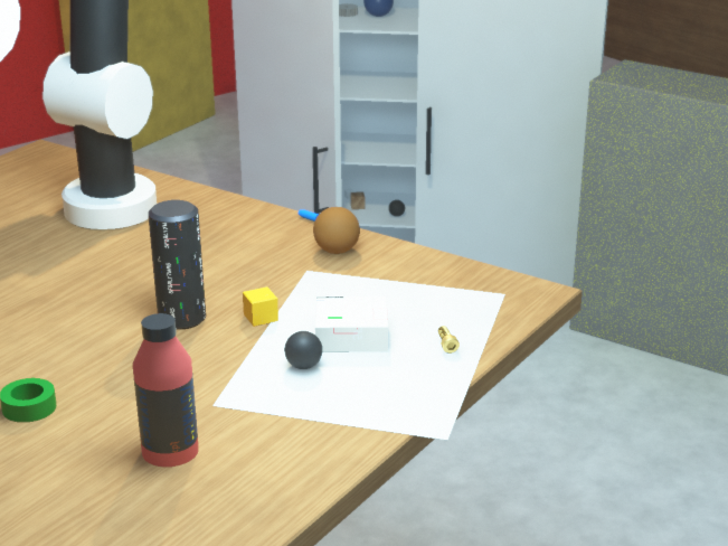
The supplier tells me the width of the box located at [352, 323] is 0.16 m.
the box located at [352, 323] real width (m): 0.16
